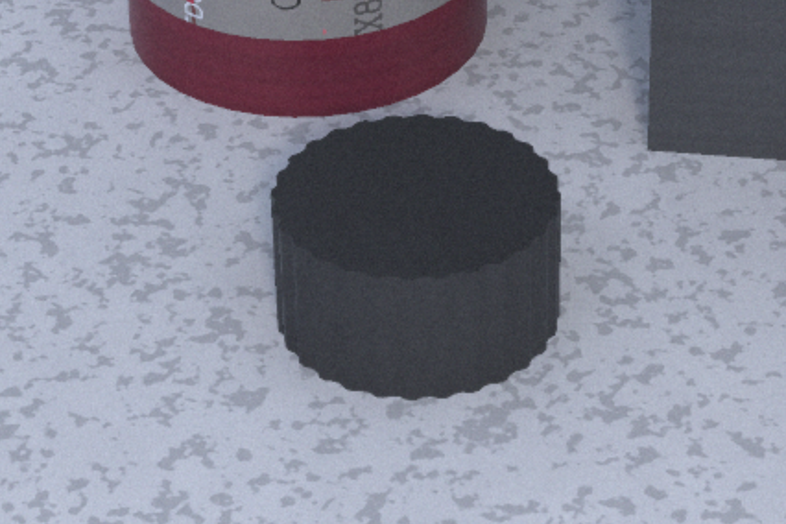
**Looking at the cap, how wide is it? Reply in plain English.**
It's about 4.2 cm across.

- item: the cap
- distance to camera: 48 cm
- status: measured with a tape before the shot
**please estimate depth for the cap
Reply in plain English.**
From what you told me, 48 cm.

